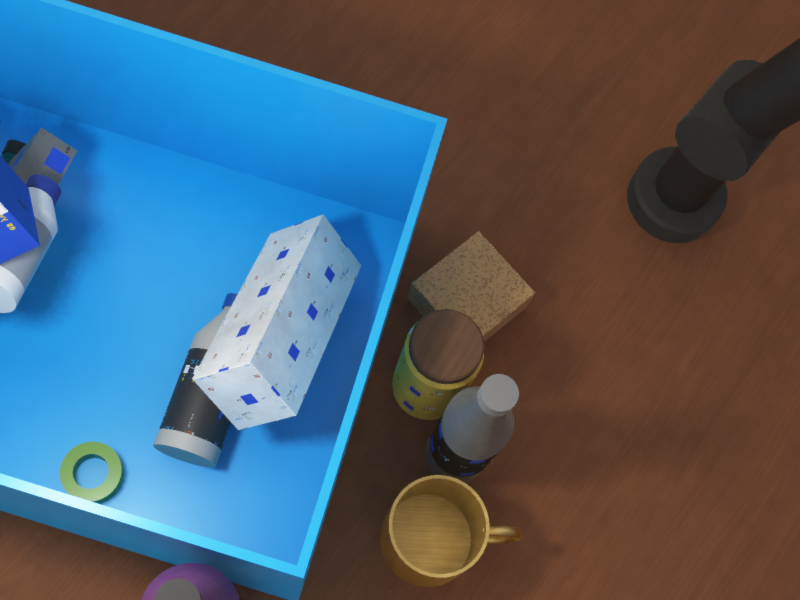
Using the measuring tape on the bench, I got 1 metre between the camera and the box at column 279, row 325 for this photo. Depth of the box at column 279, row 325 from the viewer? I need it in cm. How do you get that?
Distance = 100.0 cm (your figure)
So the depth is 100.0 cm.
